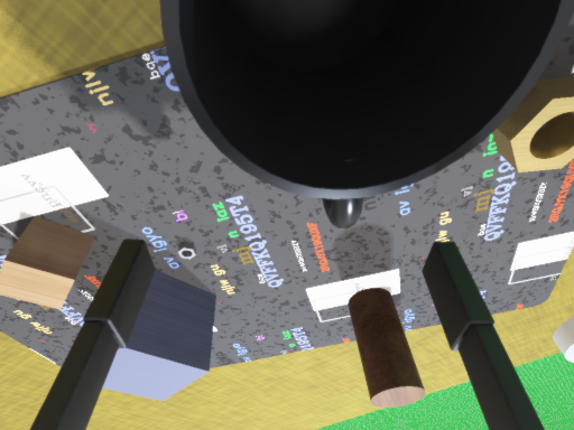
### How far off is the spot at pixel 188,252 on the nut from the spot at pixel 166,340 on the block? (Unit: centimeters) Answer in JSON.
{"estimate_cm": 5.5}

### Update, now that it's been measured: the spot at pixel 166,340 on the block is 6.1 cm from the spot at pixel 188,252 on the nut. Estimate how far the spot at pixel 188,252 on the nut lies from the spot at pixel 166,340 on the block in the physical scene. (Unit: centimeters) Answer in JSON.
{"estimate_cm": 6.1}

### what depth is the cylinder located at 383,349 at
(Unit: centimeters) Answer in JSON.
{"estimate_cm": 25.5}

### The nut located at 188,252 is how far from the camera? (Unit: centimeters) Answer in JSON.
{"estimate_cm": 24.6}

